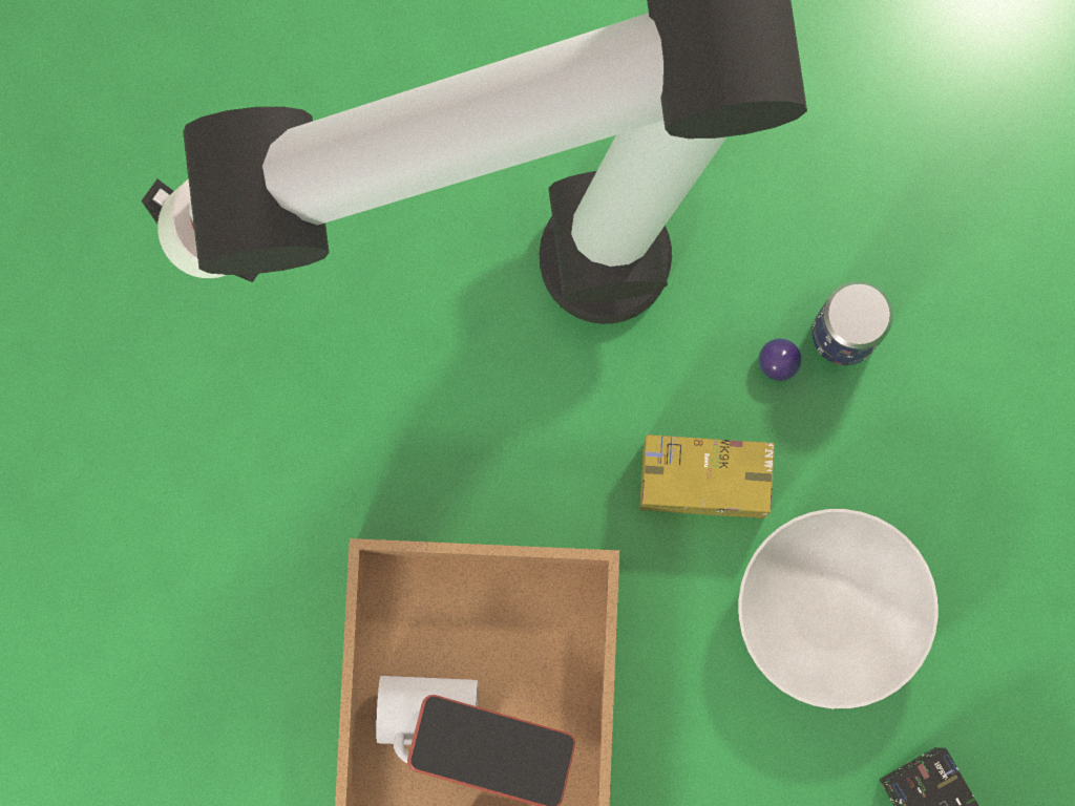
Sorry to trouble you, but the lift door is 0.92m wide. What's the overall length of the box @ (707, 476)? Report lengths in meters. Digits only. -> 0.13
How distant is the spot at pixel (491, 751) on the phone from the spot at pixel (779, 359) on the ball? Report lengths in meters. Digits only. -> 0.48
